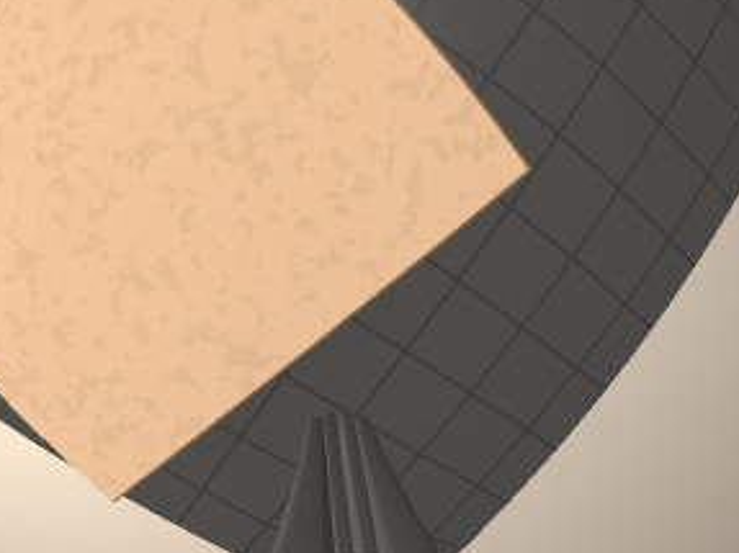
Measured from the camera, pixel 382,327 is 13.4 centimeters away.
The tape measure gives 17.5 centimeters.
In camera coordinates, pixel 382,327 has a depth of 17.5 centimeters.
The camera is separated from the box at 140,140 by 10.8 centimeters.
